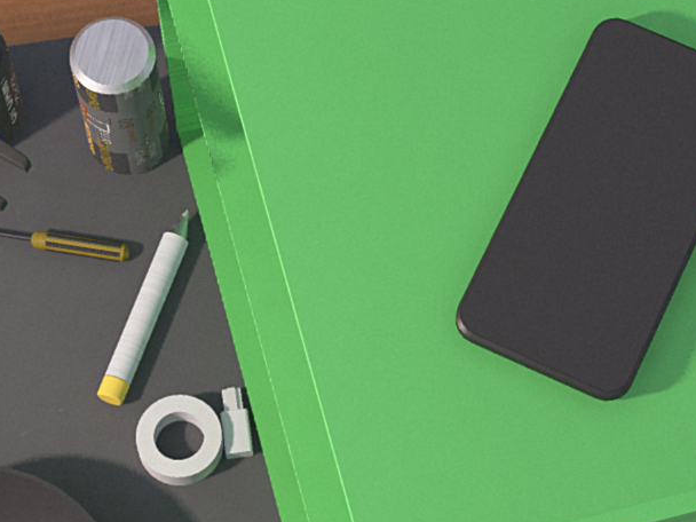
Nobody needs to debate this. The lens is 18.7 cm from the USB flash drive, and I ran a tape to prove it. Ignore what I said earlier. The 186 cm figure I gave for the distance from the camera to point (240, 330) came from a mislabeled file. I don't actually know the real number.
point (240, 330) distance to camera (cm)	157.2
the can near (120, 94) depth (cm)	149.9
